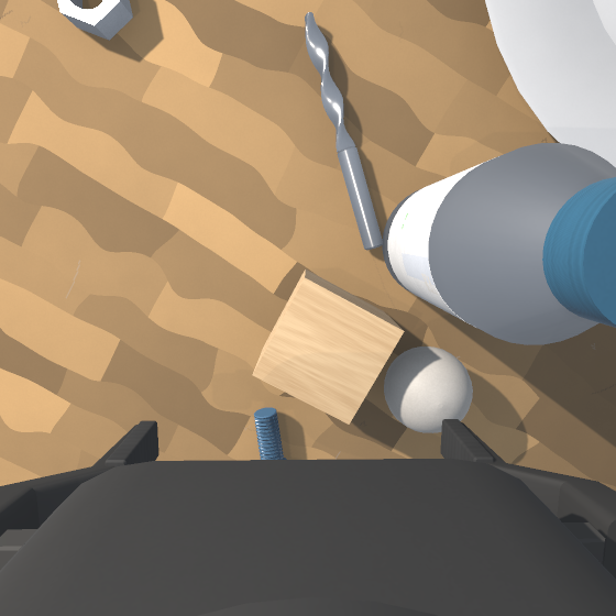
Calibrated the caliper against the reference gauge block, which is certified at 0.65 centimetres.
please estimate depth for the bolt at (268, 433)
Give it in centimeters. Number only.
20.6
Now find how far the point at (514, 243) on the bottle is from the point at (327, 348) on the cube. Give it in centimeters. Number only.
8.7
